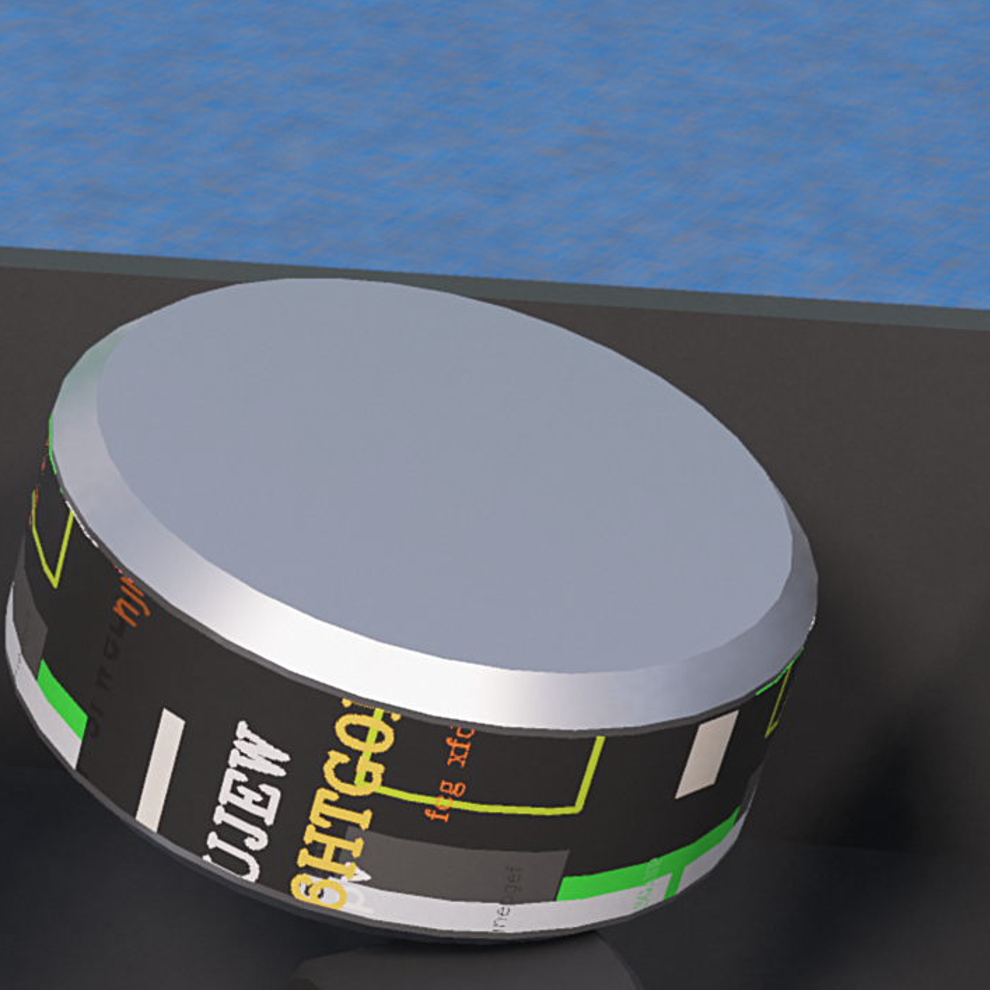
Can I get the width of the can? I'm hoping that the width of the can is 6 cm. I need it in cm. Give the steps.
Distance: about 44.8 cm
Edges: (36, 484), (771, 740)
Size in the image = sqrt((771 - 36)^2 + (740 - 484)^2) = 778 px
Focal length: about 4230 px
True size = distance * size in the image / focal length = 44.8 * 778 / 4230 = 8.2 cm
